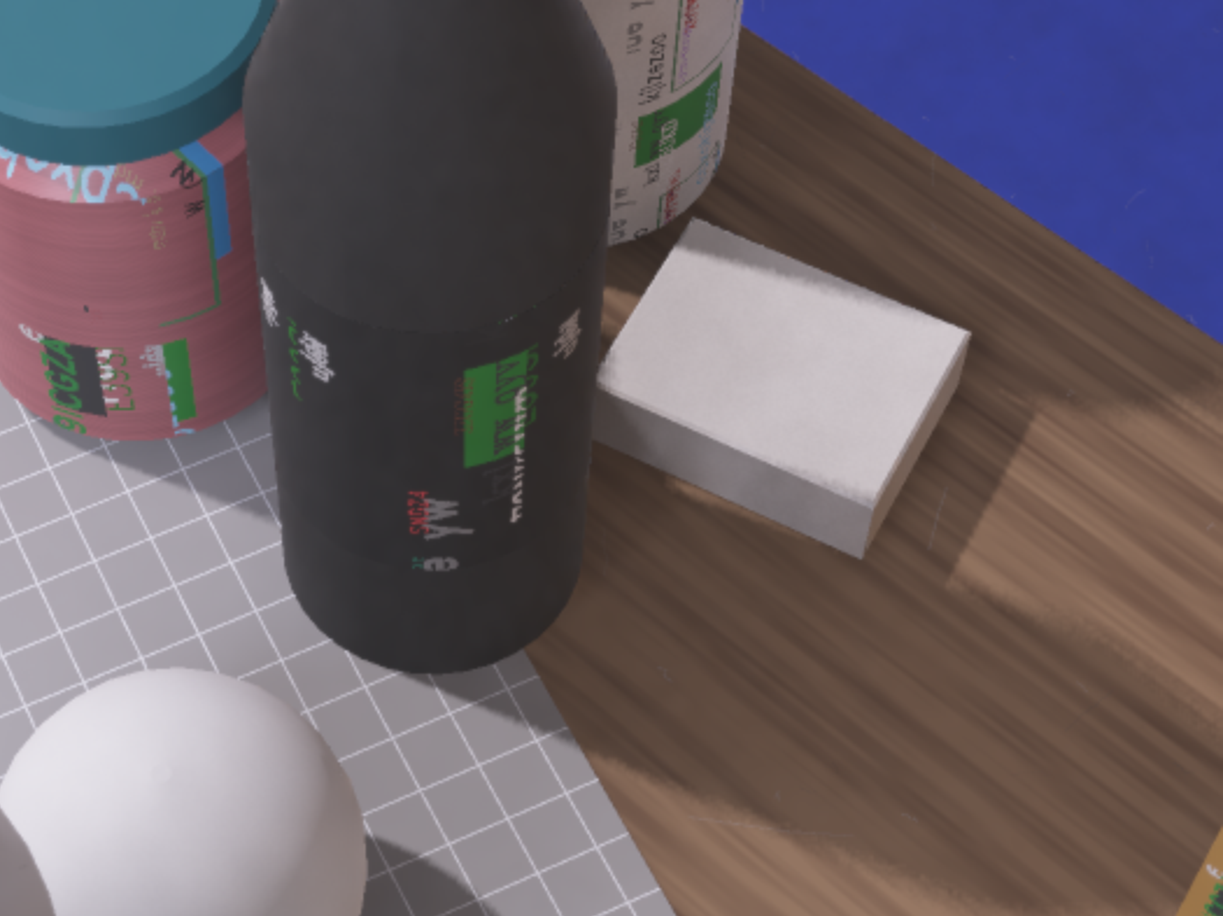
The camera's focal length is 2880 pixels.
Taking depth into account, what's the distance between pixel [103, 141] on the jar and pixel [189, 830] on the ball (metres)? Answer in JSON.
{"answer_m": 0.124}
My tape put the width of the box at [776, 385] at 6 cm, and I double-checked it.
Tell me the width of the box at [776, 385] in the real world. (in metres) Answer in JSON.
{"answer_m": 0.06}
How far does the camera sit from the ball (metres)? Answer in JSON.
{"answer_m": 0.451}
